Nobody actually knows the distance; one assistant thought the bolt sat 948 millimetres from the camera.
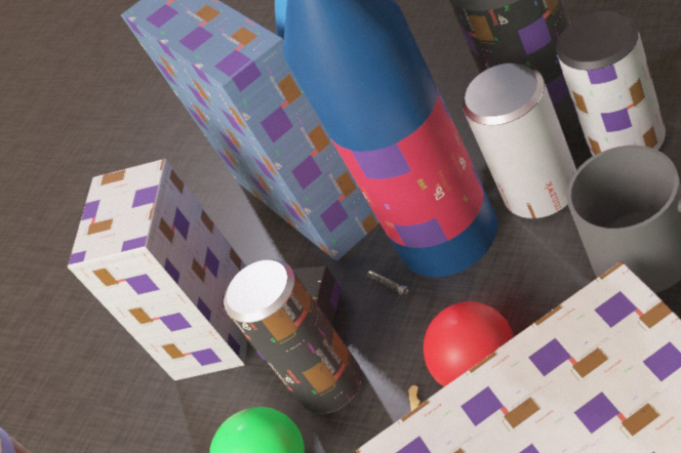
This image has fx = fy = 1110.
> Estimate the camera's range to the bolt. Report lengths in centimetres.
91.2 cm
